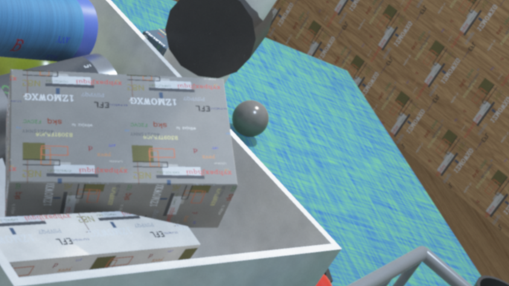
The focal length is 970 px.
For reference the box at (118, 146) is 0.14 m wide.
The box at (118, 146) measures 0.14 m across.
